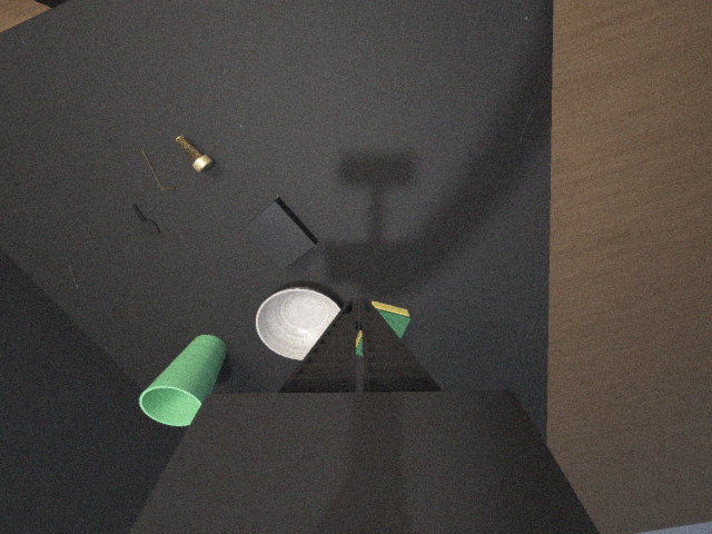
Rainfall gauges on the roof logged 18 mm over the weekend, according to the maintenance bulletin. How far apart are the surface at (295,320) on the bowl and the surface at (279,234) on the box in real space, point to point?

162 mm

